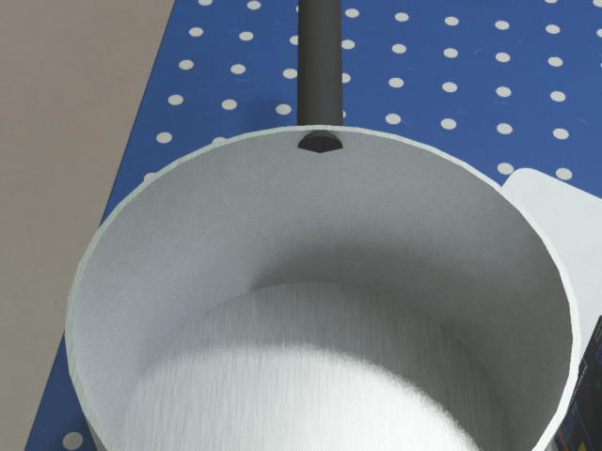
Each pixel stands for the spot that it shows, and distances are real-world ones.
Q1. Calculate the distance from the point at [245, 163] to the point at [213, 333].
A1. Roughly 10.1 centimeters

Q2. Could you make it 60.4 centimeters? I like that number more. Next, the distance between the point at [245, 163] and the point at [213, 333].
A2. Roughly 10.1 centimeters

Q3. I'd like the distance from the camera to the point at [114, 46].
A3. Roughly 201.2 centimeters

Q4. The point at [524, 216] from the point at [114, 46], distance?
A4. Roughly 170.9 centimeters

